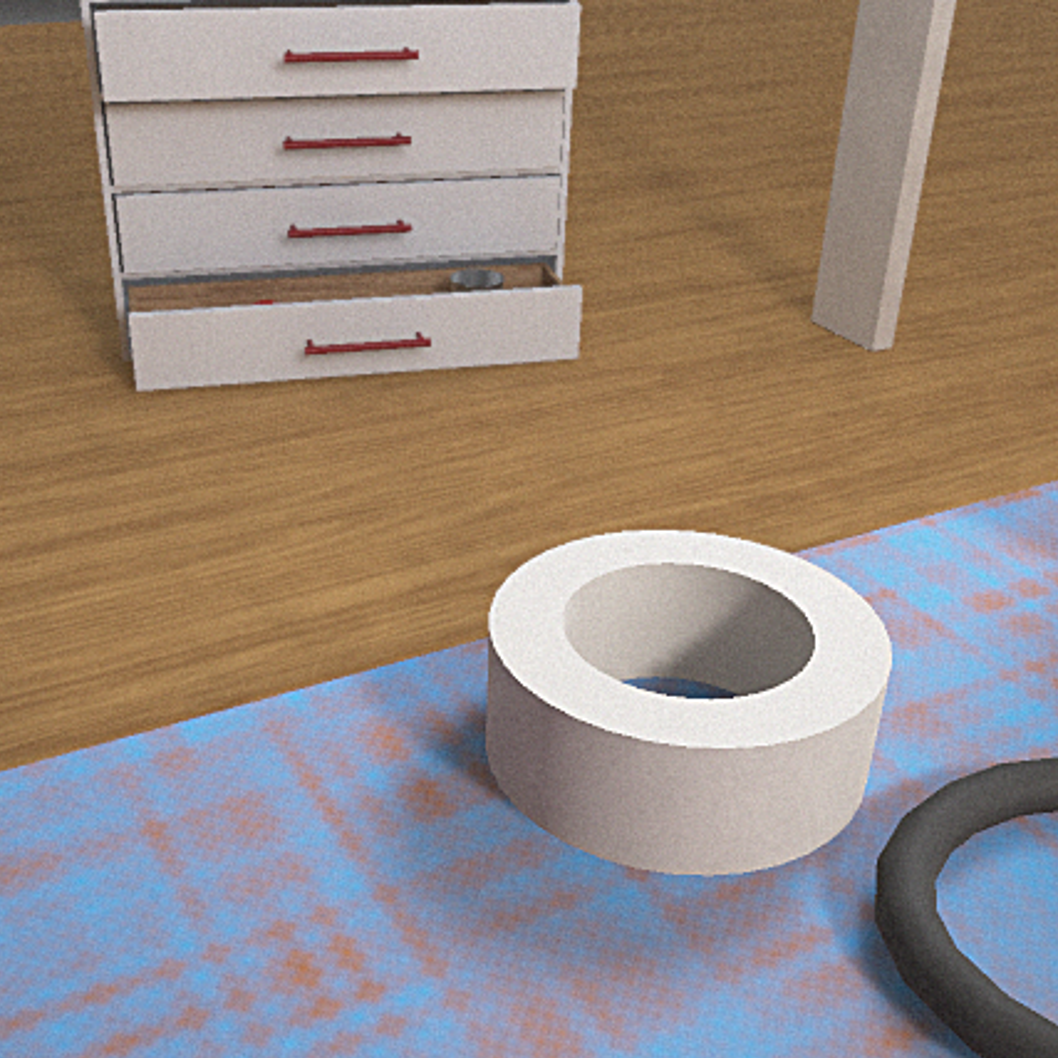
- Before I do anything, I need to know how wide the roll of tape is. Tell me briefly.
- I'd say 47 millimetres.
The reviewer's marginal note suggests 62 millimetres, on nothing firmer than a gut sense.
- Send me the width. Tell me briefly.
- Probably around 47 millimetres.
